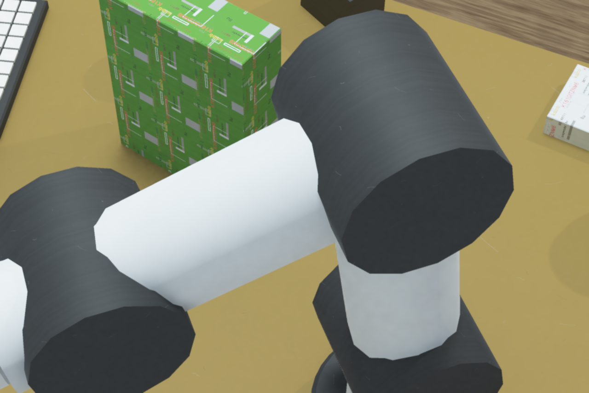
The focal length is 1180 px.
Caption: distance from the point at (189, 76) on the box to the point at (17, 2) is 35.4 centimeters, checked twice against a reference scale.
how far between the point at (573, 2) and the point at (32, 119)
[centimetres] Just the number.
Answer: 82.5
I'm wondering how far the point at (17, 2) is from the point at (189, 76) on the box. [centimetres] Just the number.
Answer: 35.4
